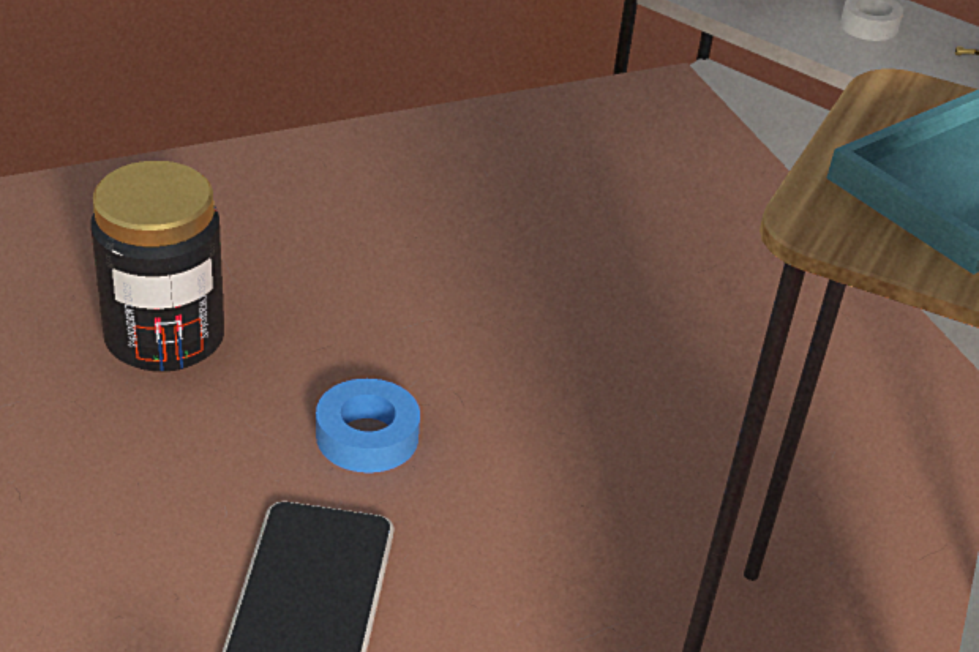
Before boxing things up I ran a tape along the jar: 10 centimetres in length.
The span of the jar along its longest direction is 10 centimetres.
